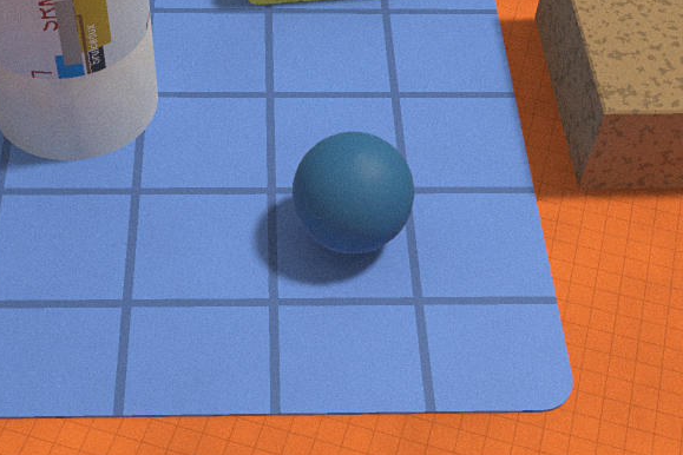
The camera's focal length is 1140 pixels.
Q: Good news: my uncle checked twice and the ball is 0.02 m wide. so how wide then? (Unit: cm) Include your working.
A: True size ~ 2.0 cm (your figure)
There's nothing to calculate: the width is 2.0 cm.
